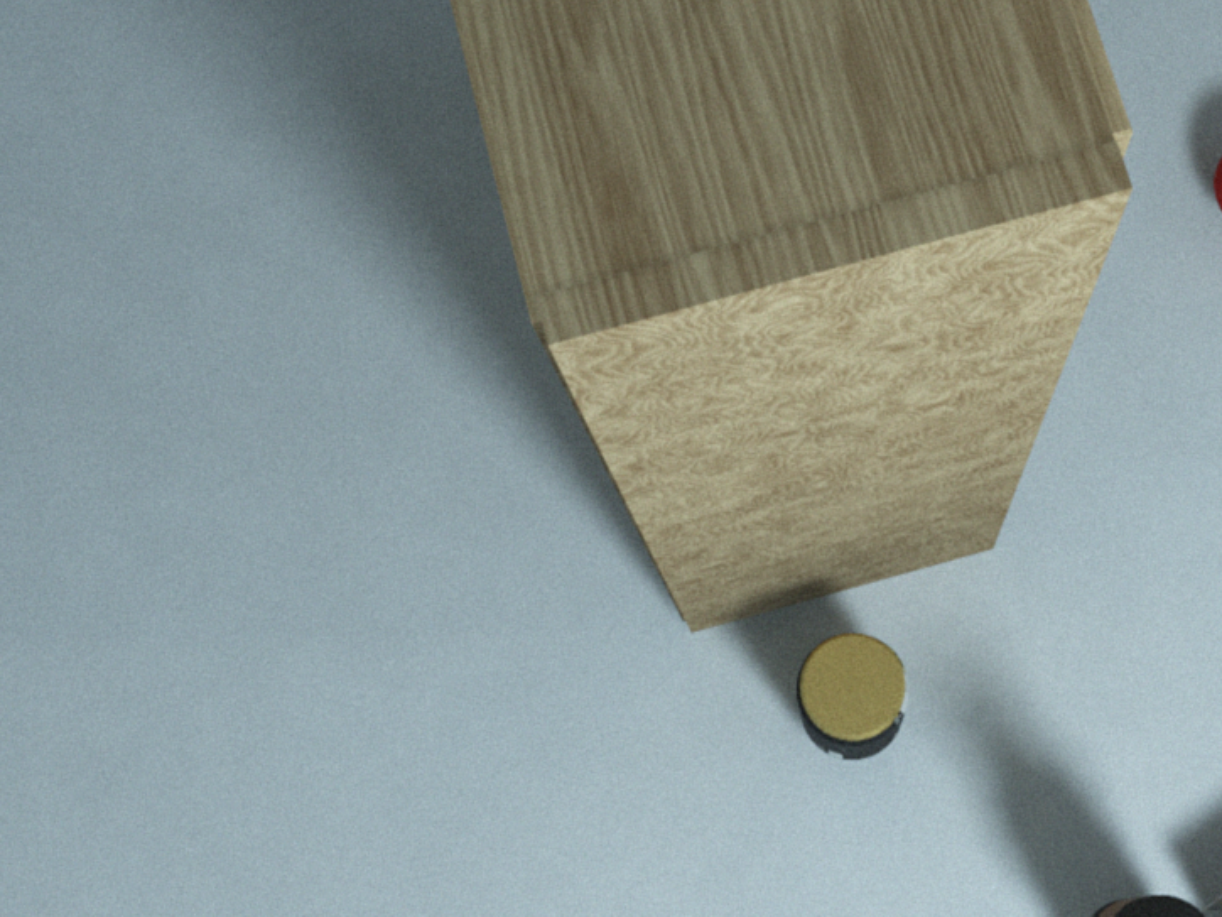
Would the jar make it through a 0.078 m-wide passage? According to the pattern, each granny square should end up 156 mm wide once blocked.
yes
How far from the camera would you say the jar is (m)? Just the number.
1.178
